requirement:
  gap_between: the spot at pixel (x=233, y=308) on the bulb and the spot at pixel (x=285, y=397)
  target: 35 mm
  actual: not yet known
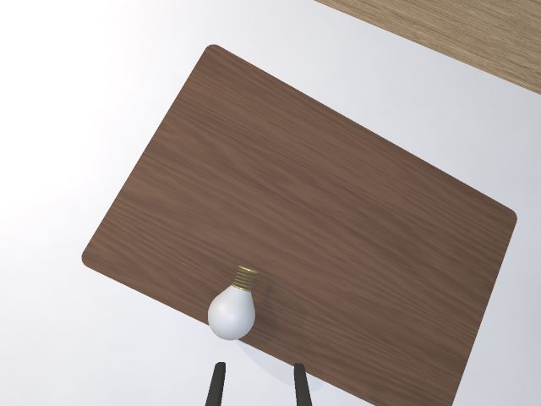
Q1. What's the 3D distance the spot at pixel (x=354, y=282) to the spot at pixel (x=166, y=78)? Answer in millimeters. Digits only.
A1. 257

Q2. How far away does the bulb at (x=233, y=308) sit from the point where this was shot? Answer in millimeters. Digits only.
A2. 249

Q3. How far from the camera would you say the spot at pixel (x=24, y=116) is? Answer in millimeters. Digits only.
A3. 277

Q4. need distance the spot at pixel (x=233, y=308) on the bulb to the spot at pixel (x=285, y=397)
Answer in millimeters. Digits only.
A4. 102

